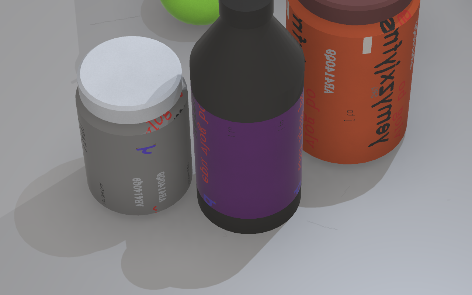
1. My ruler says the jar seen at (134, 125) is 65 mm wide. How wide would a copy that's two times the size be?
130 mm
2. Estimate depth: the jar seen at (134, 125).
828 mm
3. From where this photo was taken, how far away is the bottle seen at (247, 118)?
801 mm
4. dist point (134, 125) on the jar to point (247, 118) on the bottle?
70 mm
